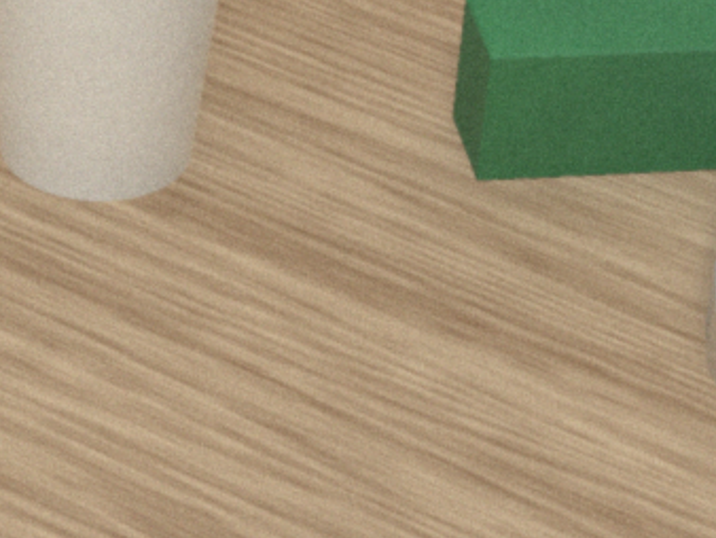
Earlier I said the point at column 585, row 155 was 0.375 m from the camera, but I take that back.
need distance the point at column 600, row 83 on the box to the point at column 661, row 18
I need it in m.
0.025
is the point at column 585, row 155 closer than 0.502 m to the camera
no
